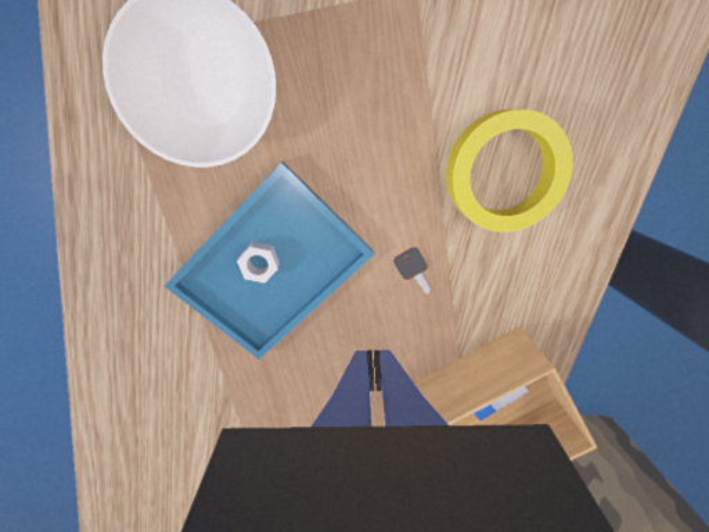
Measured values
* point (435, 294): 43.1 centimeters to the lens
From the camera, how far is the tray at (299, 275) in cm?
41.2 centimeters
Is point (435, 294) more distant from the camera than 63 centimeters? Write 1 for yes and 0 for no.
0
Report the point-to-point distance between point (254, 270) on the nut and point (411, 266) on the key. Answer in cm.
15.2 centimeters
